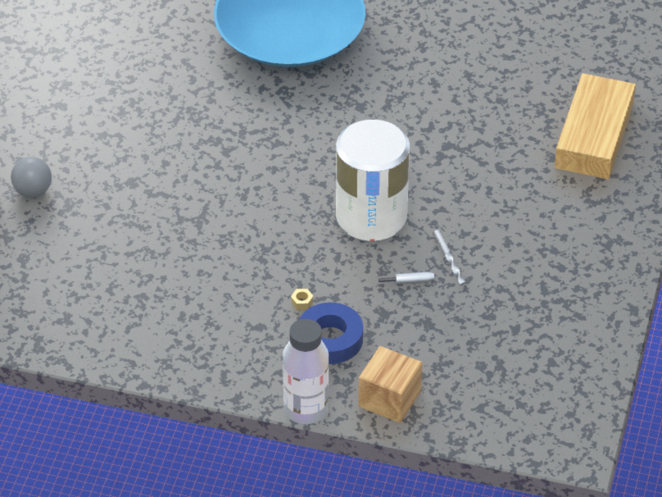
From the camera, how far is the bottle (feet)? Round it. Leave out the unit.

8

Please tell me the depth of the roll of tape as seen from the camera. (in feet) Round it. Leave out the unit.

9

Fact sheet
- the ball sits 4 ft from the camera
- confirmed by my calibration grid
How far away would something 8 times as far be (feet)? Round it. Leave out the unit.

32

